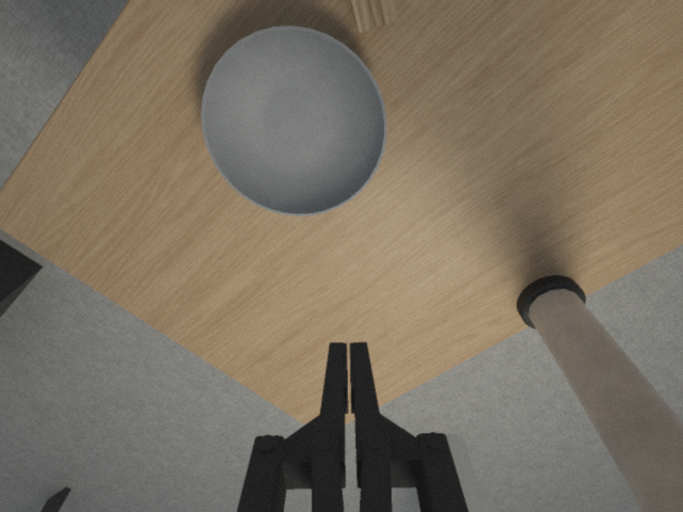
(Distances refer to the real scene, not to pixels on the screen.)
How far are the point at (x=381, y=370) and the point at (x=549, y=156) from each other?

The straight-line distance between the point at (x=381, y=370) and the point at (x=549, y=156) is 411 millimeters.

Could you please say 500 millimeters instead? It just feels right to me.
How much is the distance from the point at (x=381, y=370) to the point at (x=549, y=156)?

Straight-line distance, the point at (x=381, y=370) to the point at (x=549, y=156): 411 millimeters.

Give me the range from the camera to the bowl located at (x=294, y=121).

The distance from the camera to the bowl located at (x=294, y=121) is 421 millimeters.

